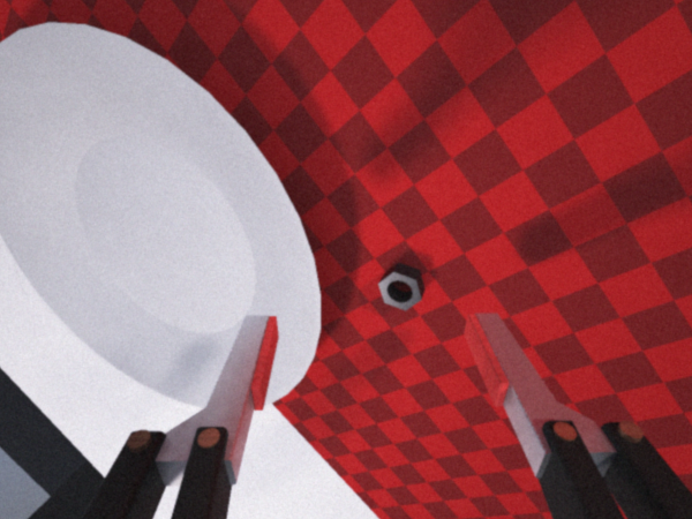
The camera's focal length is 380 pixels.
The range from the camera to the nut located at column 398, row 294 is 160 millimetres.
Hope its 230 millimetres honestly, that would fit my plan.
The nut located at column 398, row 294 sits 160 millimetres from the camera.
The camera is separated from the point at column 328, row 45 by 127 millimetres.
